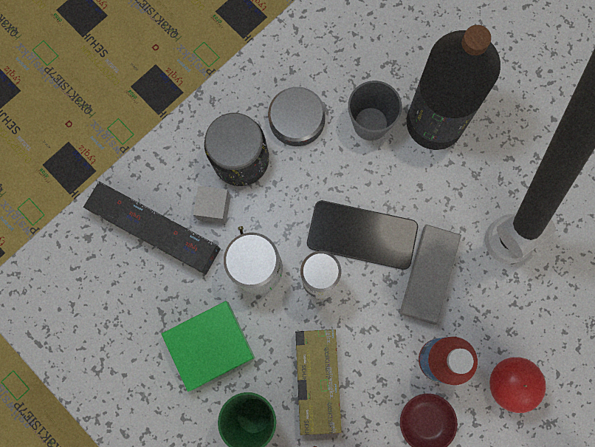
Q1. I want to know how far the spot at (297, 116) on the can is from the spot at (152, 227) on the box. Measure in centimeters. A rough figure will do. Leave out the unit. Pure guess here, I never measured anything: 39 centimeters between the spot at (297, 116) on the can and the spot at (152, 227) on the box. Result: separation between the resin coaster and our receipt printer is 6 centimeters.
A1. 27

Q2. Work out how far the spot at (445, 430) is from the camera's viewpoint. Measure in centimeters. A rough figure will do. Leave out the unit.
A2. 105

